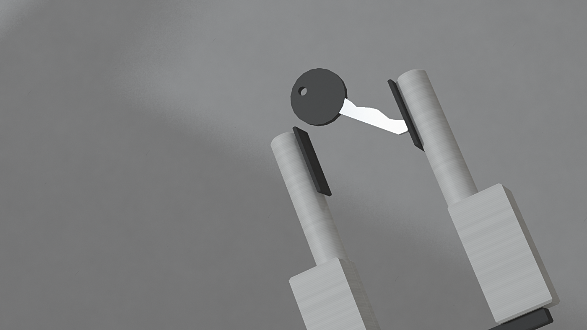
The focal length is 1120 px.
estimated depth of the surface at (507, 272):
17.1 inches
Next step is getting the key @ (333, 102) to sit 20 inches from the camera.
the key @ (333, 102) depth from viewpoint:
18.9 inches
